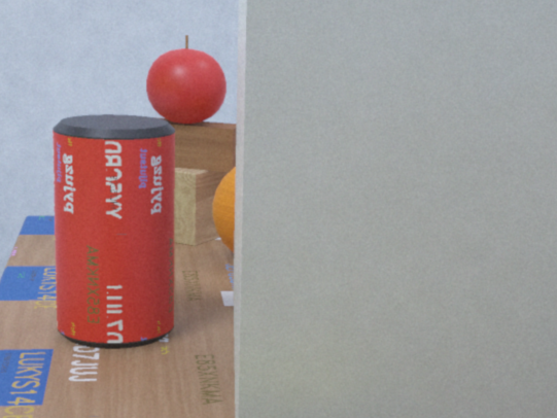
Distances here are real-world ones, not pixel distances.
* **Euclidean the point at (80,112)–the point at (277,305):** 290 cm.
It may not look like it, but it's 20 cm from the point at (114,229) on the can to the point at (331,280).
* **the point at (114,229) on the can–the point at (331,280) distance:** 20 cm.
